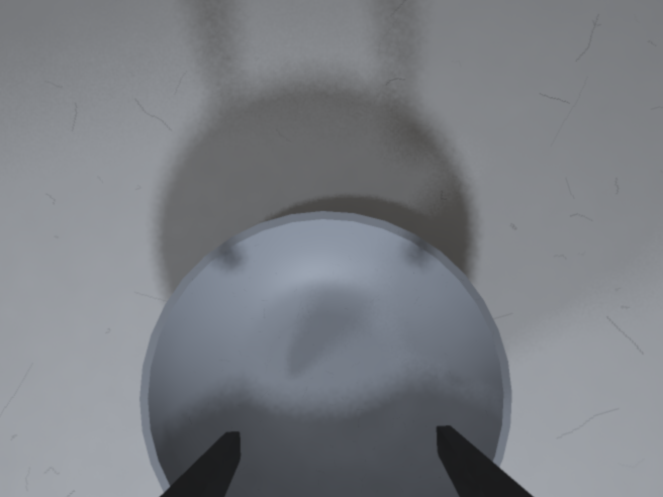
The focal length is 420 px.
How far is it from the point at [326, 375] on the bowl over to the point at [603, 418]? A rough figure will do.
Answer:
0.12 m
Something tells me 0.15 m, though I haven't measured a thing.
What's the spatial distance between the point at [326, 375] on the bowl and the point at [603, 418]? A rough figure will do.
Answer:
0.12 m
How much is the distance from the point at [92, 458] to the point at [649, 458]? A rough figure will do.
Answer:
0.24 m
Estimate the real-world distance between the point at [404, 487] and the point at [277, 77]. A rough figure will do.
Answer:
0.18 m
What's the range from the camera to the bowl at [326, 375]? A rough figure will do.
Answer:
0.18 m
